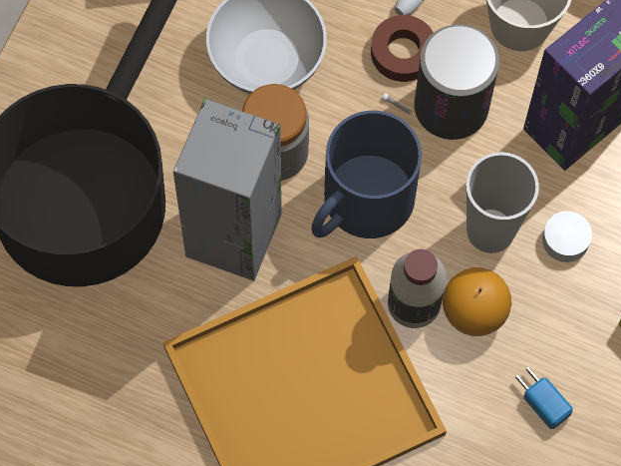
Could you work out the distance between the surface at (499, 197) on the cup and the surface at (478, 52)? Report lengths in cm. 14 centimetres
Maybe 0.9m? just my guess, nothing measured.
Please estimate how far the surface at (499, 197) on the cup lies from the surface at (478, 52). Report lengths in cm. 14 centimetres
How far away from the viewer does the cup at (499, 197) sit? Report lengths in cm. 185 centimetres
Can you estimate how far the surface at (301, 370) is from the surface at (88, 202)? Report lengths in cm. 27 centimetres
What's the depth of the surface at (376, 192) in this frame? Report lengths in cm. 188 centimetres
